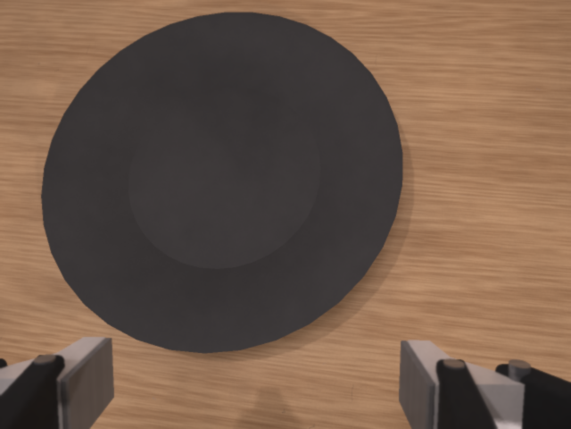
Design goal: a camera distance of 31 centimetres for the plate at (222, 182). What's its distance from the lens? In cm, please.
About 22.5 cm
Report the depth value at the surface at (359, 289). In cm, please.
About 20.6 cm
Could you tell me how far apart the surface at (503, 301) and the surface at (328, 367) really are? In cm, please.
About 8.6 cm
